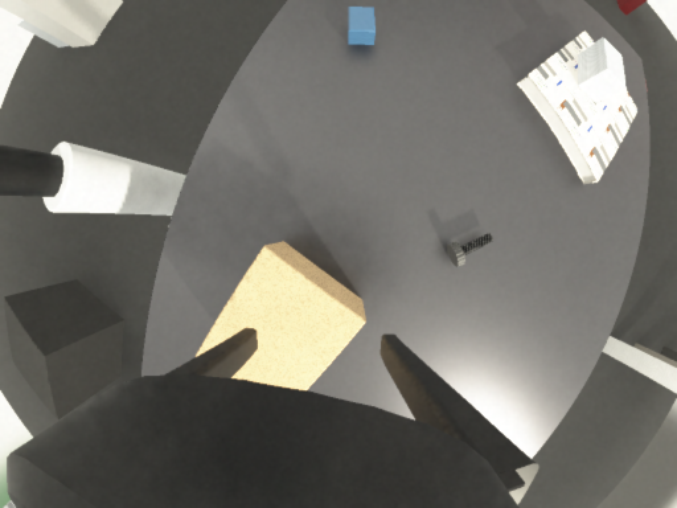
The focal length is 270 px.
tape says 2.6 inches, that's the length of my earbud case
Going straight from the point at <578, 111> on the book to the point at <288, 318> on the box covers 12.8 inches.
